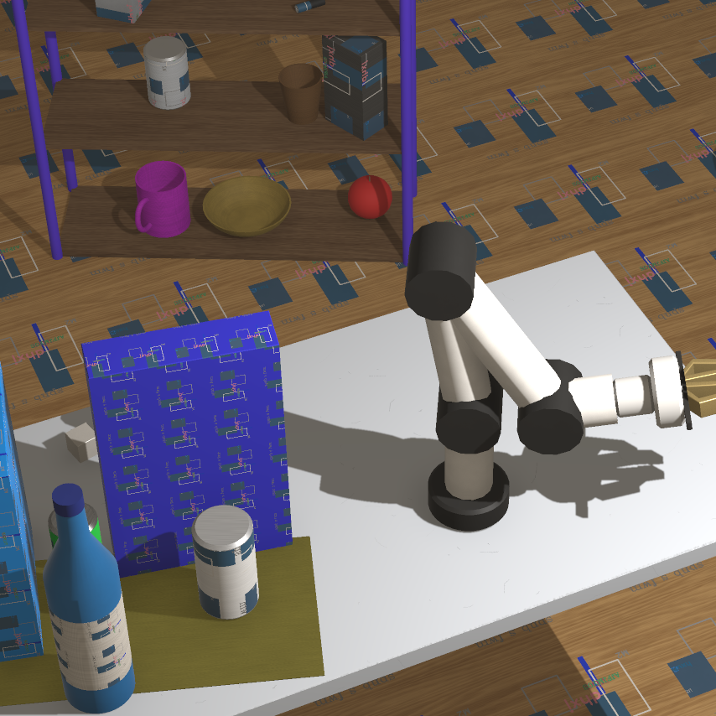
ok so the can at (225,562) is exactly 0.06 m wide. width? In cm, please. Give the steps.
Real size: about 6.0 cm (your figure)
There's nothing to calculate: the width is 6.0 cm.
